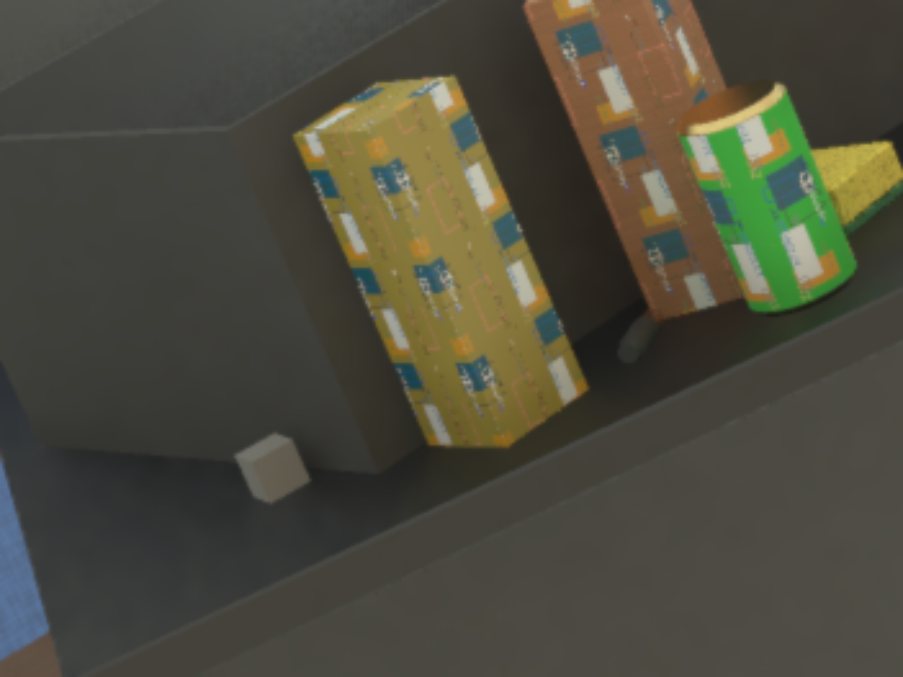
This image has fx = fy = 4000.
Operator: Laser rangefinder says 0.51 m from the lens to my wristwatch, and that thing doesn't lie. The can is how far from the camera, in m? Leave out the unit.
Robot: 2.25
